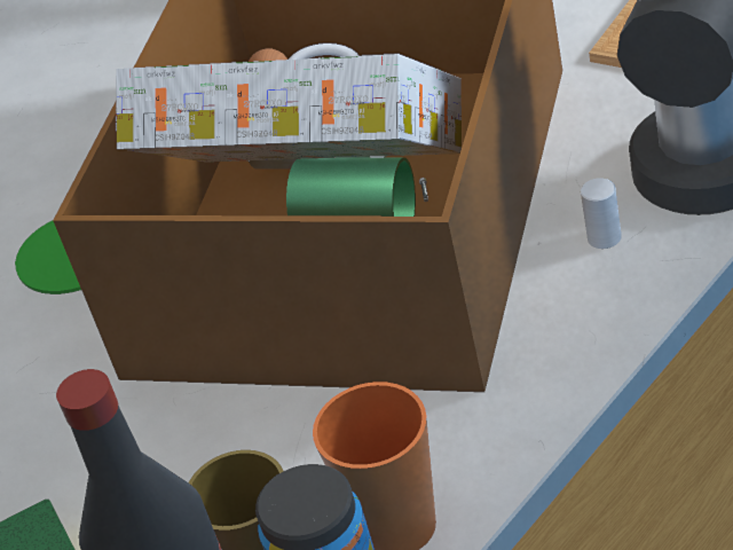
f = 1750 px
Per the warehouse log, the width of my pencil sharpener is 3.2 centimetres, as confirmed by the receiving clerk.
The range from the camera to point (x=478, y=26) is 156.9 centimetres.
